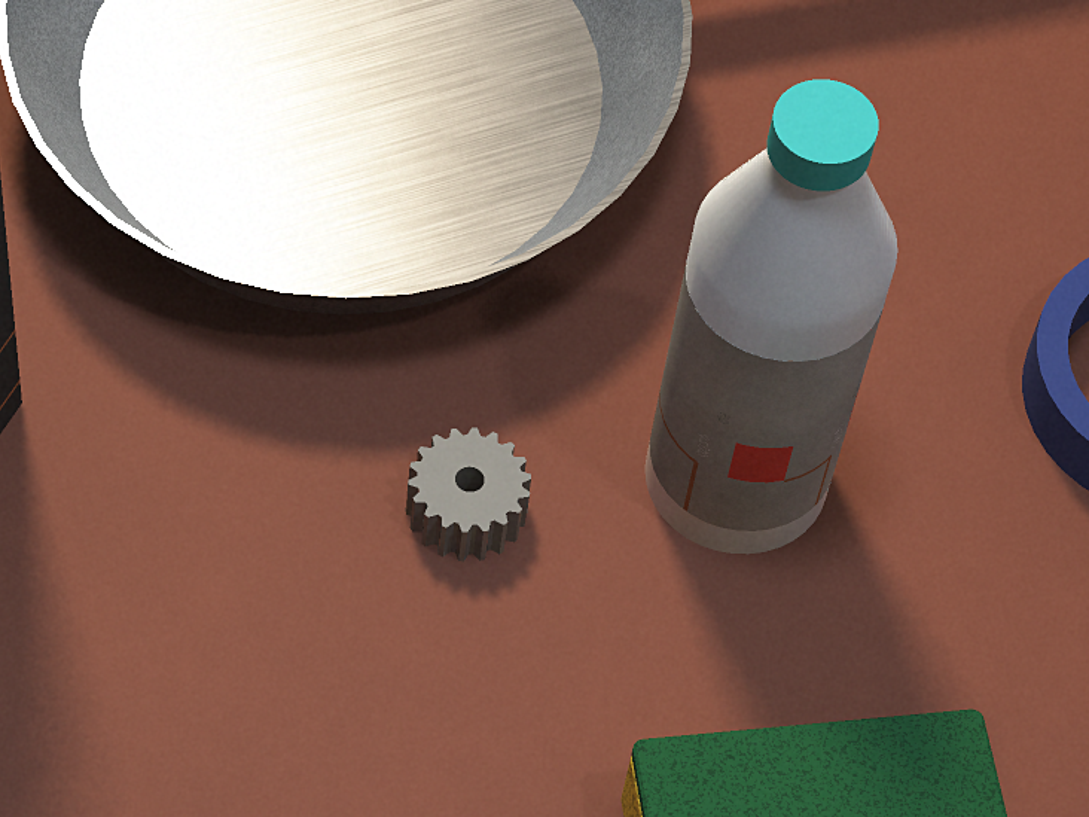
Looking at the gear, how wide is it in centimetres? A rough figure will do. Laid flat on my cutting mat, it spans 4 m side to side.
It looks closer to 4 cm, so I'd double-check that 4 m.

